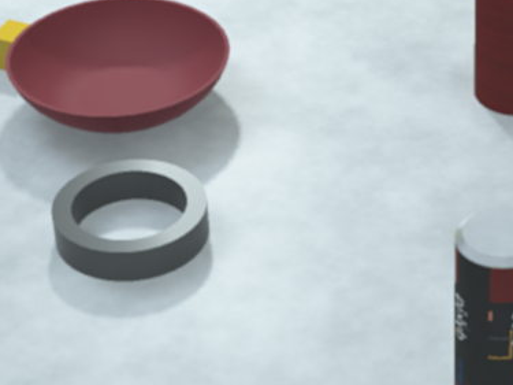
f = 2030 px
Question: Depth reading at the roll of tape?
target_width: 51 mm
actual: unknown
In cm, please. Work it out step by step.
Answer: Actual size ≈ 9.9 cm
Opposite edges: (53, 227), (207, 214)
Size in the image = √((207 − 53)² + (227 − 214)²) = 155 px
Distance from the camera = focal length × actual size / size in the image = 2030 × 9.9 / 155 = 129.7 cm
